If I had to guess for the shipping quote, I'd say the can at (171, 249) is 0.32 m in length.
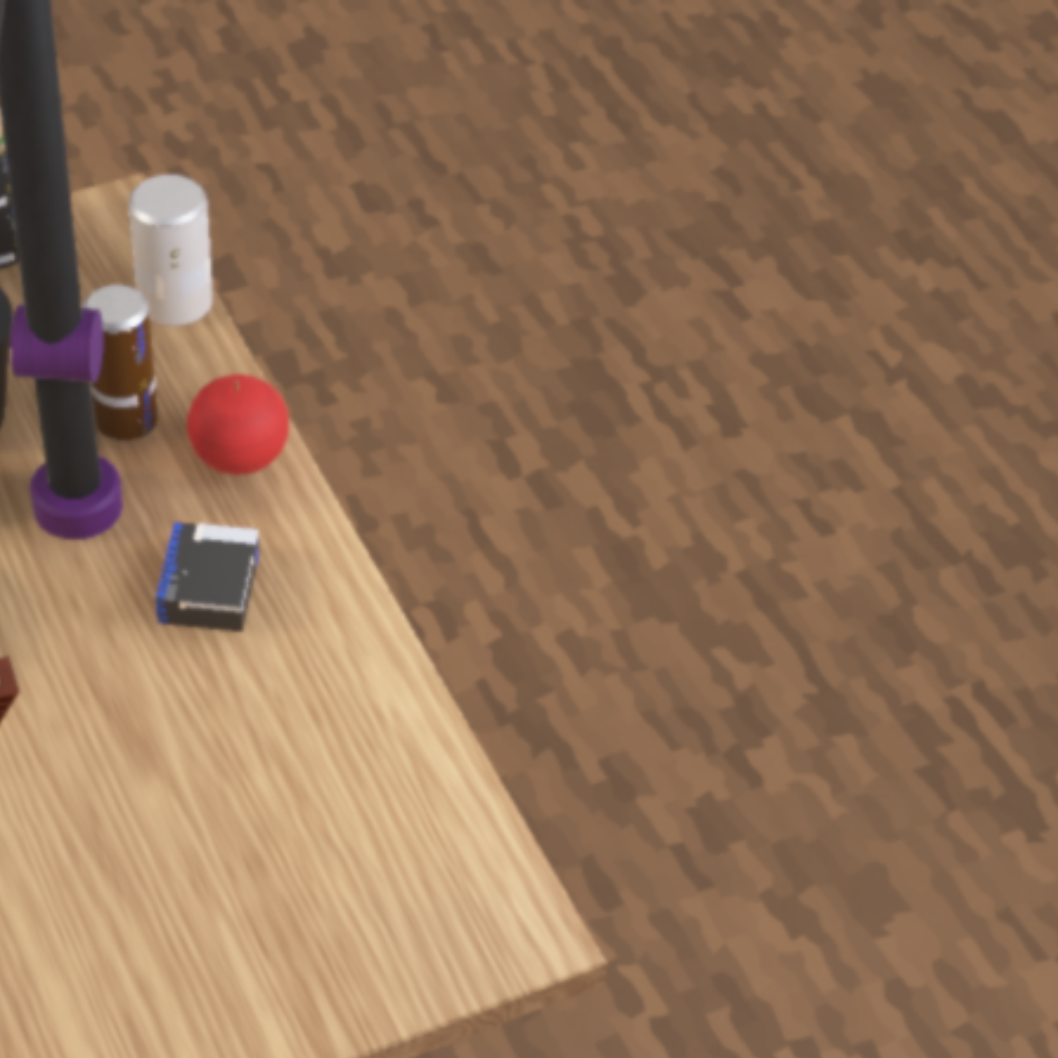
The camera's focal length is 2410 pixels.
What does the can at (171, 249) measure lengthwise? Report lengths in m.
0.13
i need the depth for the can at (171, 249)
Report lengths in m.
2.04
